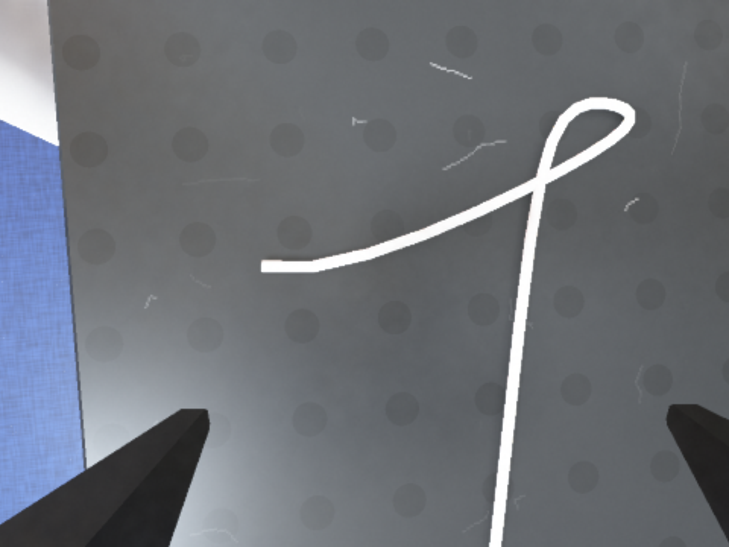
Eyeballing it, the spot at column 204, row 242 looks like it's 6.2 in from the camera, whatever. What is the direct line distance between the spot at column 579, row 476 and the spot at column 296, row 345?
4.5 in
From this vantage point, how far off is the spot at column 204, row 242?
6.7 in
